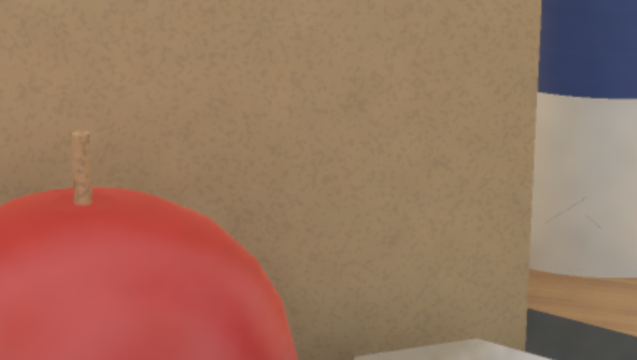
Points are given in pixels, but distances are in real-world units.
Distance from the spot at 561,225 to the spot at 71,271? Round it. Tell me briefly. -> I'd say 0.17 m.
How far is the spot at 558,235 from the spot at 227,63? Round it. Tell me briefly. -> I'd say 0.13 m.
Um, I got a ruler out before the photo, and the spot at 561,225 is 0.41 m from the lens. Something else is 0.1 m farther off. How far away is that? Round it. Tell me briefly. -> That would be 0.51 m.
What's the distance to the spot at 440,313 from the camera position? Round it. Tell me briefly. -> The camera is 0.33 m from the spot at 440,313.
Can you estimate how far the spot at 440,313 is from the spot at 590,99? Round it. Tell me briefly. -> It comes to 0.09 m.
